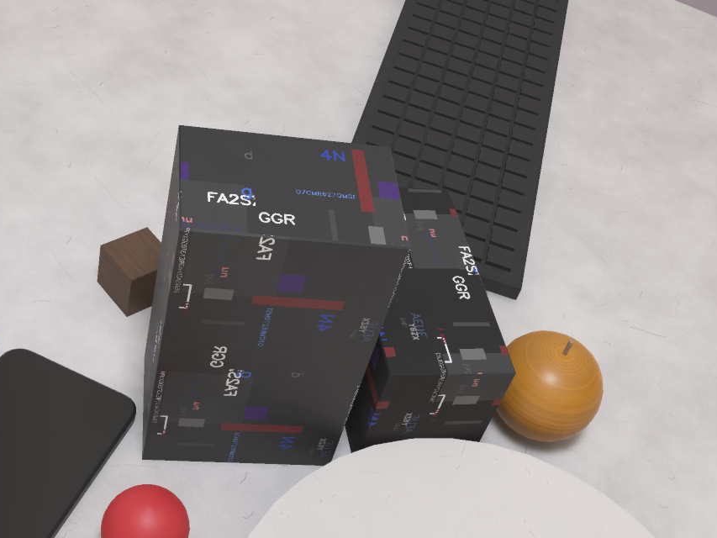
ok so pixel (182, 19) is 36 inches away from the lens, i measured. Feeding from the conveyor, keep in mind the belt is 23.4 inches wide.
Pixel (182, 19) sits 36 inches from the camera.
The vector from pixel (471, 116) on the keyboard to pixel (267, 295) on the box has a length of 15.8 inches.
